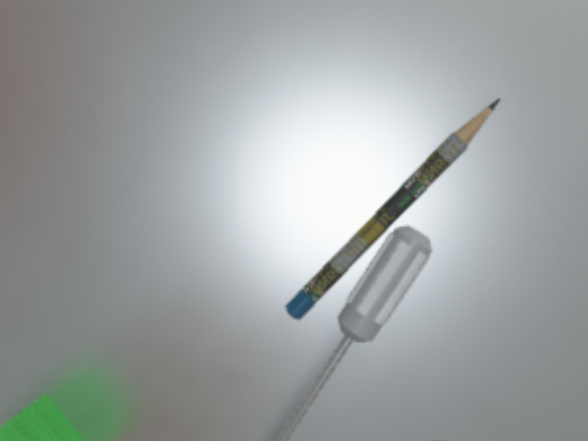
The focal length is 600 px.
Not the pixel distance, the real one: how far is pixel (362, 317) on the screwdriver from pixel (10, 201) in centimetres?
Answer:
12.9 cm
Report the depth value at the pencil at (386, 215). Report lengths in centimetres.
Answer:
19.7 cm
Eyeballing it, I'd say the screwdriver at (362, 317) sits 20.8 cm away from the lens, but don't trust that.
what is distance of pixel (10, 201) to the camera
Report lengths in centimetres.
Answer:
21.4 cm
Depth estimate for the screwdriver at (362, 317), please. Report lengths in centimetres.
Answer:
19.4 cm
